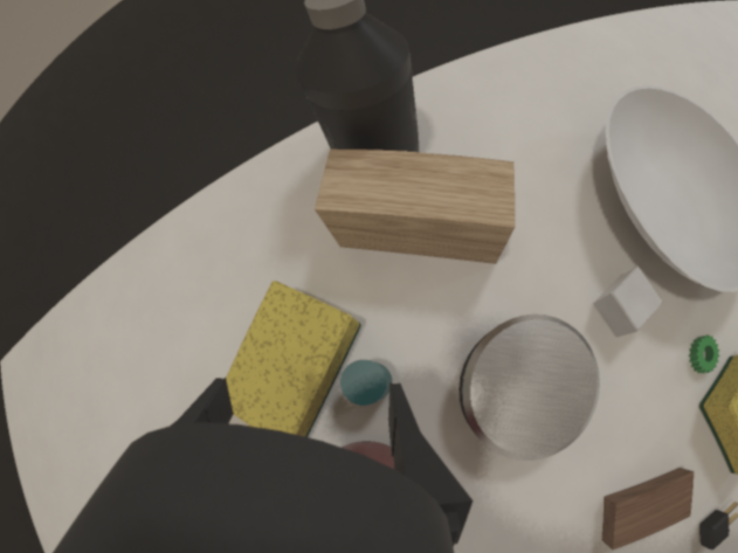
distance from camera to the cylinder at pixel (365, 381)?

about 19.3 centimetres

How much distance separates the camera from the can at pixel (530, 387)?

about 17.4 centimetres

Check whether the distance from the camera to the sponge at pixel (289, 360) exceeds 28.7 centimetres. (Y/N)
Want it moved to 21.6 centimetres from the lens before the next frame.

N

